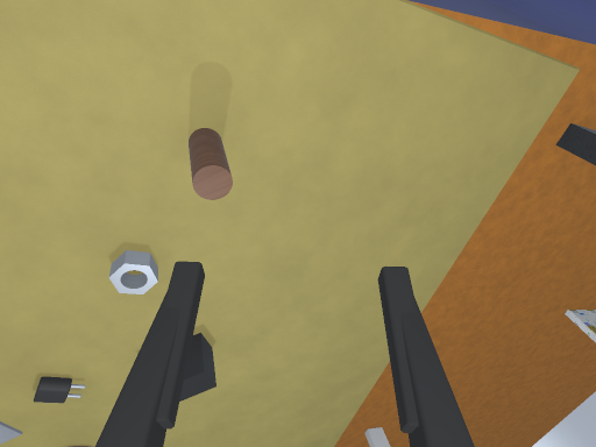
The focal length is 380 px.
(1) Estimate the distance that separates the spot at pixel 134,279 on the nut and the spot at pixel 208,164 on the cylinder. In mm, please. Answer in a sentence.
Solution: The spot at pixel 134,279 on the nut and the spot at pixel 208,164 on the cylinder are 184 mm apart.
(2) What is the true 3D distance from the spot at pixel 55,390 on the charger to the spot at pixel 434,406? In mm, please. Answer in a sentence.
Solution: From the spot at pixel 55,390 on the charger to the spot at pixel 434,406 it is 490 mm.
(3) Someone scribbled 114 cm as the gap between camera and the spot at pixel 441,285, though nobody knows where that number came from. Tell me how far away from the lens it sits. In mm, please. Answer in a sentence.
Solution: In camera coordinates, the spot at pixel 441,285 has a depth of 2079 mm.
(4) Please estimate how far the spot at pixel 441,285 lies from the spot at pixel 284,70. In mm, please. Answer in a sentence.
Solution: Taking depth into account, the spot at pixel 441,285 and the spot at pixel 284,70 are 1996 mm apart.
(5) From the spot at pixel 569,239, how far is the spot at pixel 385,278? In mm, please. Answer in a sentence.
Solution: The 3D distance between the spot at pixel 569,239 and the spot at pixel 385,278 comes to 2549 mm.
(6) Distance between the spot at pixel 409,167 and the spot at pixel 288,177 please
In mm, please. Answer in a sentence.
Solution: Going straight from the spot at pixel 409,167 to the spot at pixel 288,177 covers 134 mm.
